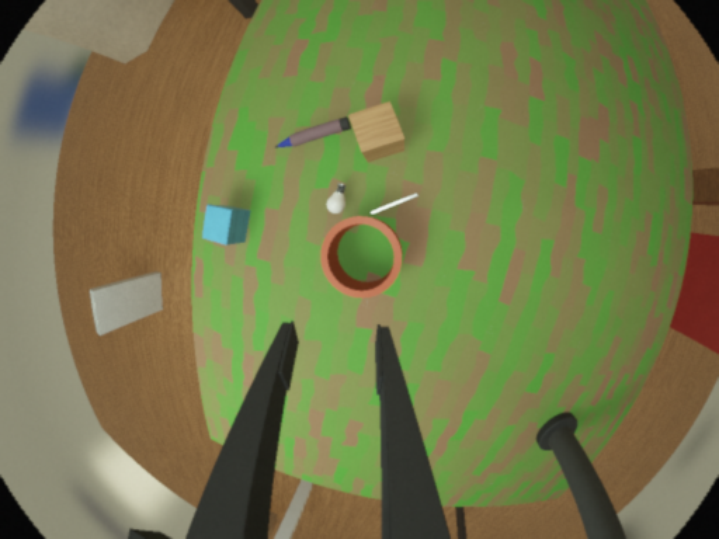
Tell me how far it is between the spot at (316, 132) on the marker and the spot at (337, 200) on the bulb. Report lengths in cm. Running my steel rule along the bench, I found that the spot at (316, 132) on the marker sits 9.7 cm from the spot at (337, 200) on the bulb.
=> 9.7
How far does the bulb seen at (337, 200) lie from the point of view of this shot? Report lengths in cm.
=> 30.4
